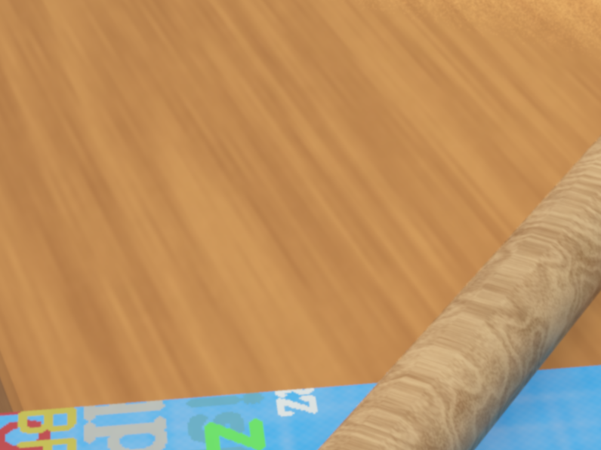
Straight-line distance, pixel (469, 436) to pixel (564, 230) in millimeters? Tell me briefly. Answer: Close to 69 millimetres.
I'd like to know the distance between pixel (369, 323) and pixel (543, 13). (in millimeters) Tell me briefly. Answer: Roughly 175 millimetres.
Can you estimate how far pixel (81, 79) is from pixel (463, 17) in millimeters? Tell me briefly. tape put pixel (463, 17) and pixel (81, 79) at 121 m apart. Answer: It looks closer to 121 millimetres, so I'd double-check that 121 m.
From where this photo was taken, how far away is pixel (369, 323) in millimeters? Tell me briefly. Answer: Pixel (369, 323) sits about 461 millimetres away.
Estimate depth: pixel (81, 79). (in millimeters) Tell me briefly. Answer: About 569 millimetres.
